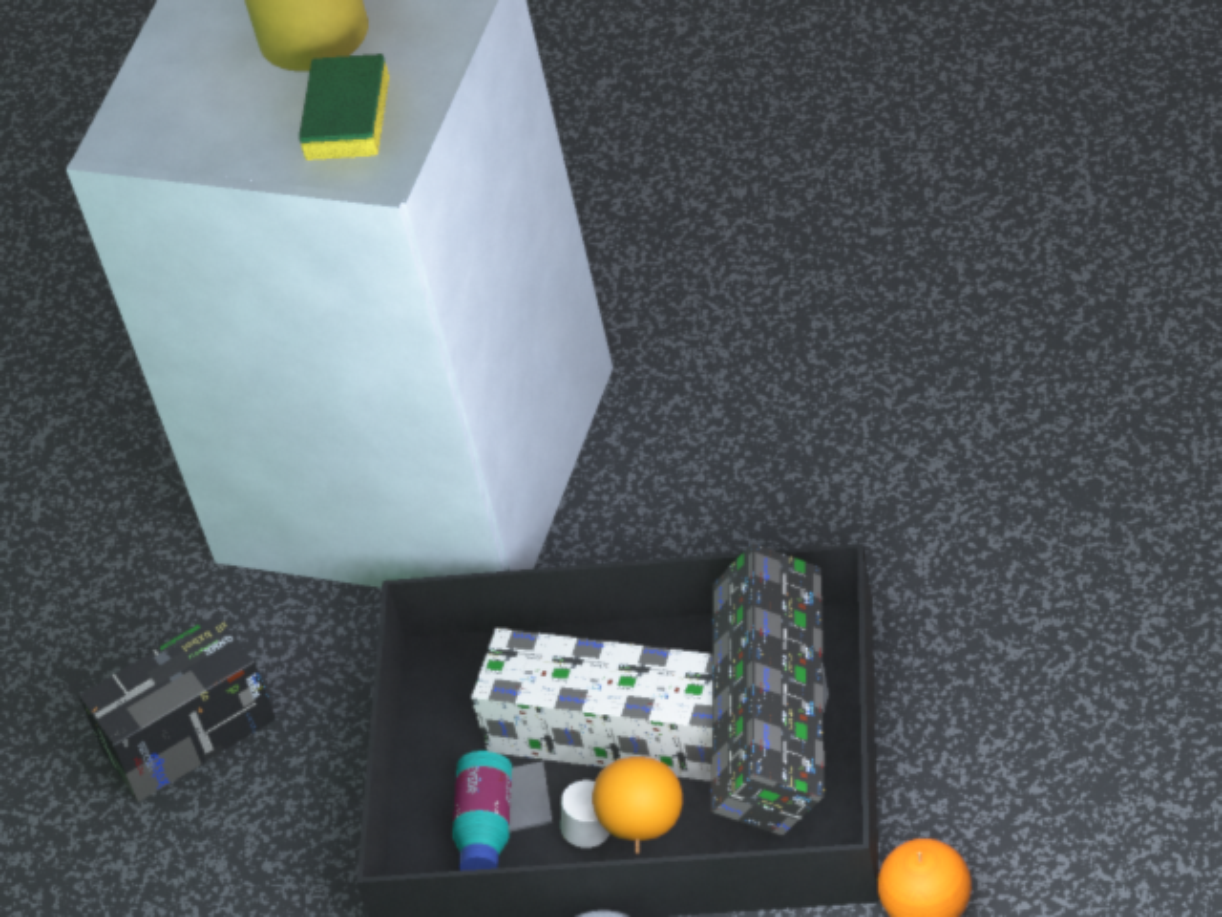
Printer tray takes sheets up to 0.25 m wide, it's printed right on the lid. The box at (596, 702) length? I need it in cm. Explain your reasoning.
Depth ≈ 298.8 cm
Edges: (477, 689), (710, 717)
Apparent size = √((710 - 477)² + (717 - 689)²) = 235 px
Focal length ≈ 3750 px
Real size = depth × apparent size / focal length = 298.8 × 235 / 3750 = 18.7 cm
